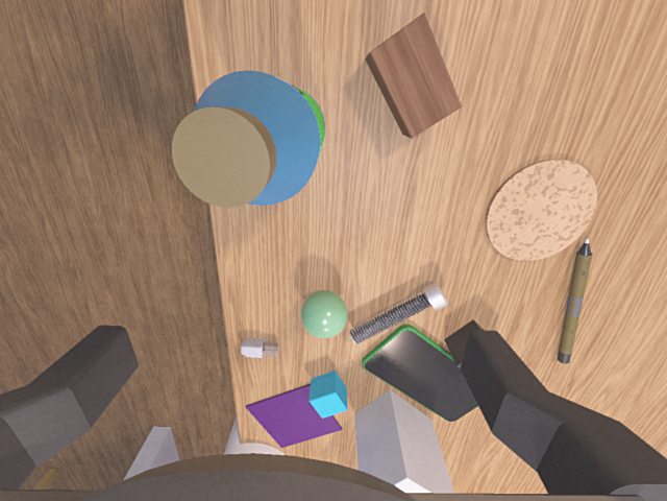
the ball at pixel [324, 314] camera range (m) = 0.252
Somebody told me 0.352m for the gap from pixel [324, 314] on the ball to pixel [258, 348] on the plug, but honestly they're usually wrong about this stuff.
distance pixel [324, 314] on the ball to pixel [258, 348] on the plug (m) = 0.094
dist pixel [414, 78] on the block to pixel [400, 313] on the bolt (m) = 0.189
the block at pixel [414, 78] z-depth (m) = 0.184
